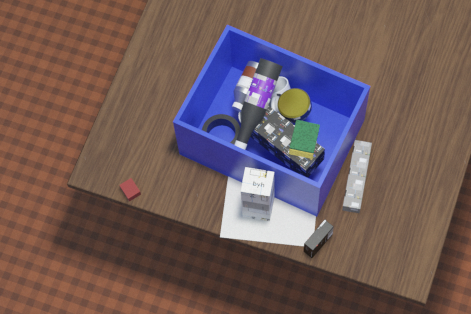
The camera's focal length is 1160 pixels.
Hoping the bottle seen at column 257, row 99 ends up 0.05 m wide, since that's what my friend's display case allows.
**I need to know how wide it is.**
0.06 m

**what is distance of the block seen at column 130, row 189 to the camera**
3.02 m

